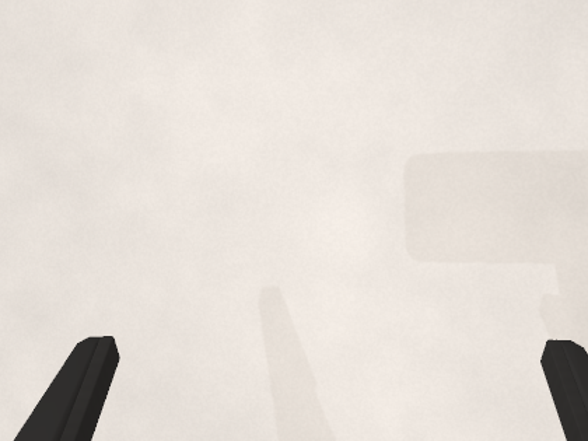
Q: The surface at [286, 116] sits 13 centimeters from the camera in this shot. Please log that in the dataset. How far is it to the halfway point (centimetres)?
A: That comes to 6.5cm.
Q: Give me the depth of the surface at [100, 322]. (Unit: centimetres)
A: Measured from the camera, the surface at [100, 322] is 14.6cm away.
